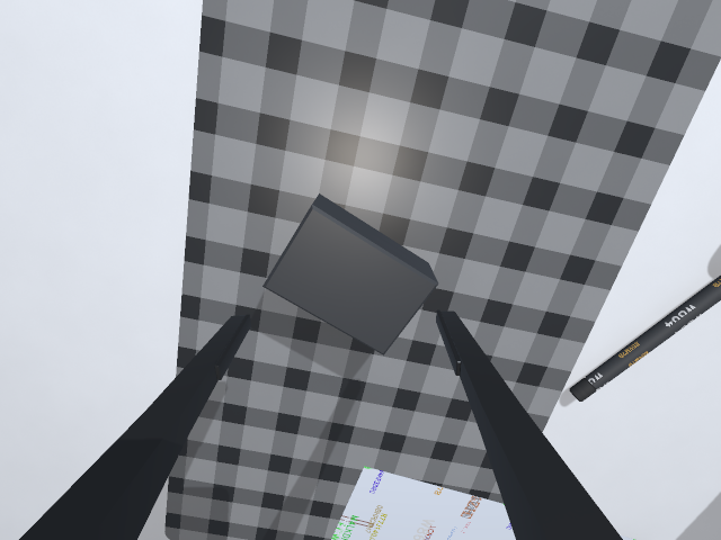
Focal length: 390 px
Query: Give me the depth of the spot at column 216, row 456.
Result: Approx. 270 millimeters
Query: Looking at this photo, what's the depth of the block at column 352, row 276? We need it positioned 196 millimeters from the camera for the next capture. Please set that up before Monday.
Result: Approx. 187 millimeters
